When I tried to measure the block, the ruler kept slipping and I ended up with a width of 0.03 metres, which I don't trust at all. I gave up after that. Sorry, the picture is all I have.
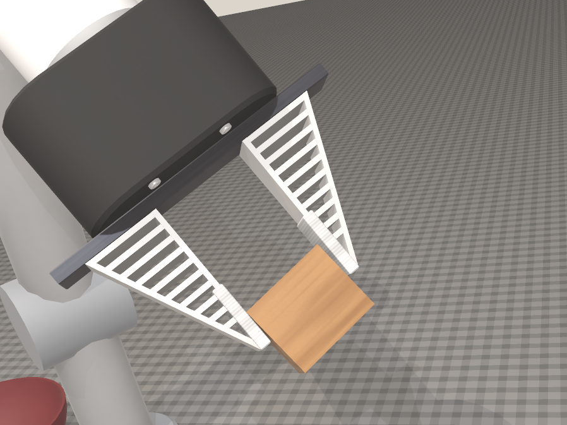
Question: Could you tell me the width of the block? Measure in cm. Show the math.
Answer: Distance from the camera ≈ 29.3 cm
Opposite edges: (272, 345), (346, 274)
Size in pixels = √((346 − 272)² + (345 − 274)²) = 103 px
Focal length ≈ 750 px
Actual size = distance from the camera × size in pixels ÷ focal length = 29.3 × 103 ÷ 750 = 4.0 cm
